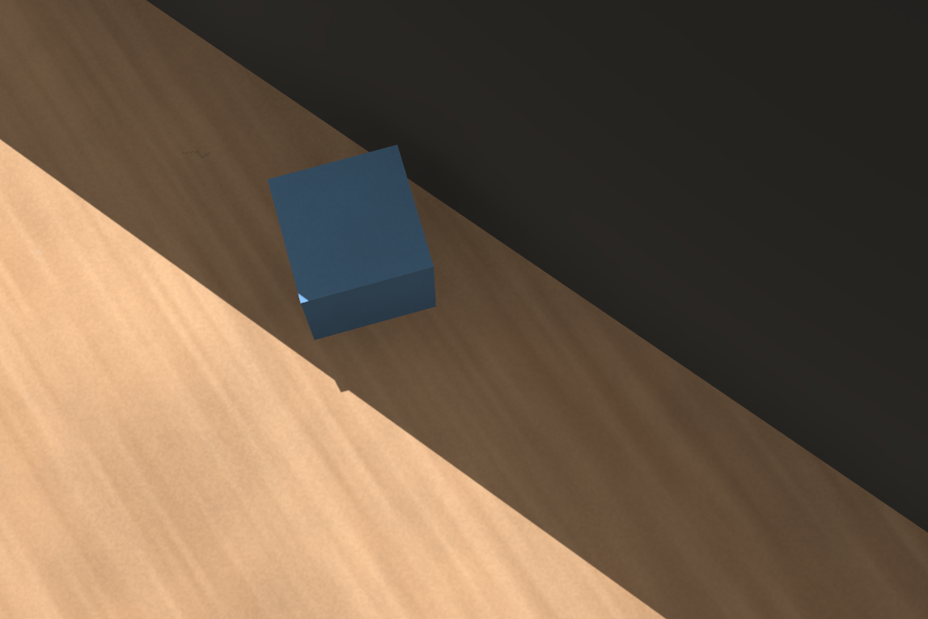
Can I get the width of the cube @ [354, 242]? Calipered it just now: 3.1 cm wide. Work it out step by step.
True size = 3.1 cm (your figure)
No estimate is needed, so the answer is 3.1 cm.
